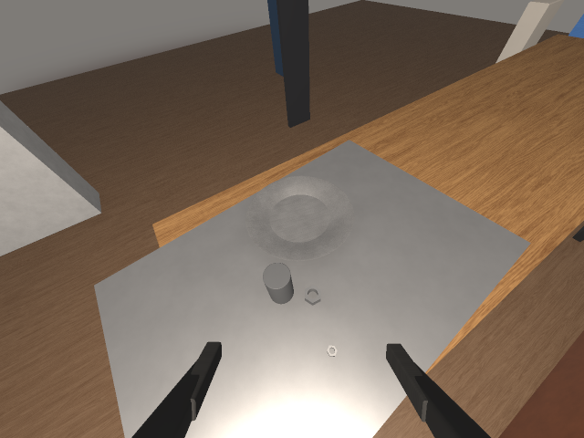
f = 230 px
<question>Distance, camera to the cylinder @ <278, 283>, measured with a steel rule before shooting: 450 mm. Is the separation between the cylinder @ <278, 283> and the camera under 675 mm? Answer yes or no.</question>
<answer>yes</answer>
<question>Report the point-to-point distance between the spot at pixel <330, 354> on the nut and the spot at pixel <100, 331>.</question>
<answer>I get 1636 mm.</answer>
